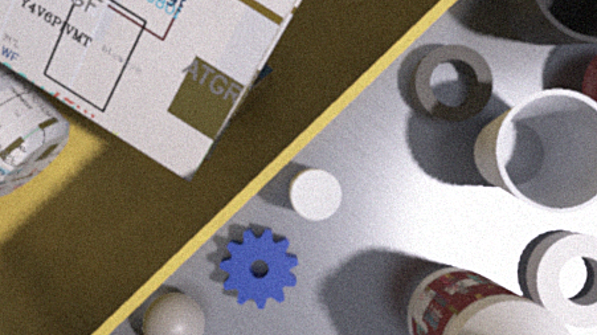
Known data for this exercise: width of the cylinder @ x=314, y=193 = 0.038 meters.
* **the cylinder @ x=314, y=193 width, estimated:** 0.038 meters
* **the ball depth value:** 0.498 meters
